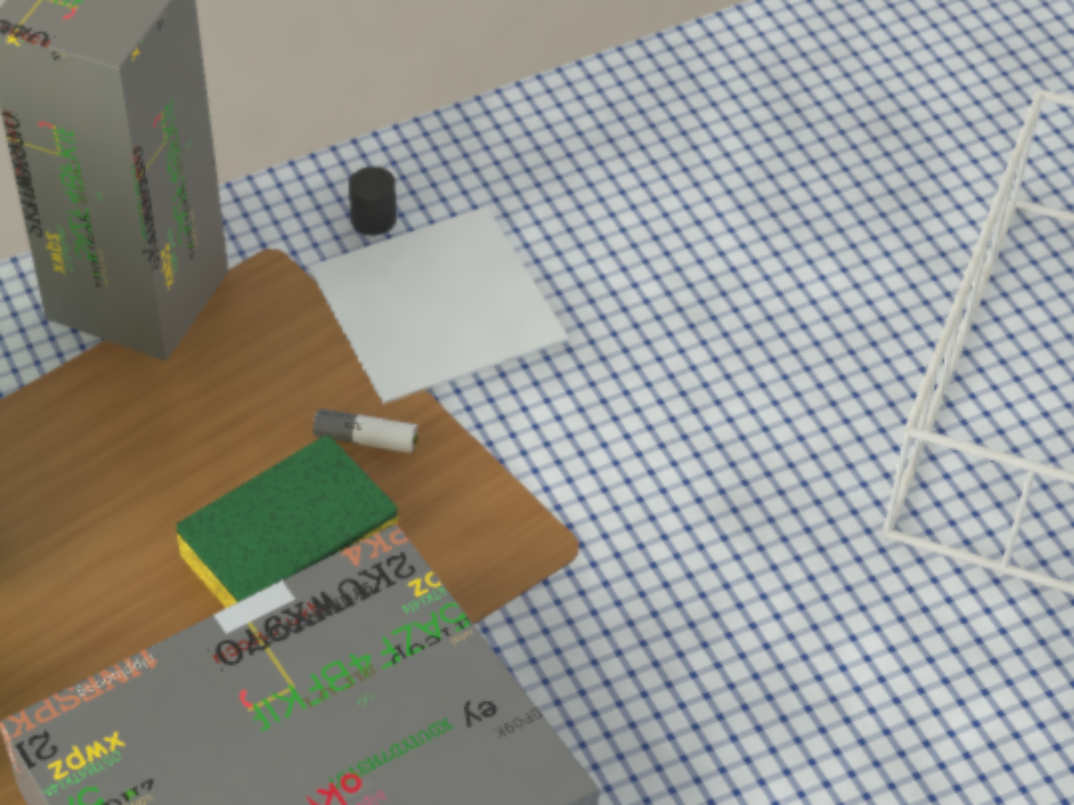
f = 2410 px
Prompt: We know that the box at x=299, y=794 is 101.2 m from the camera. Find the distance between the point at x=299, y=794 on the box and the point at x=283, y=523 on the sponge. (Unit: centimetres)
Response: 17.1 cm

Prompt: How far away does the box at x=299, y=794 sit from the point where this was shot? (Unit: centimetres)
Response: I think there's been a mix-up: it looks like 101.2 cm, not 101.2 m.

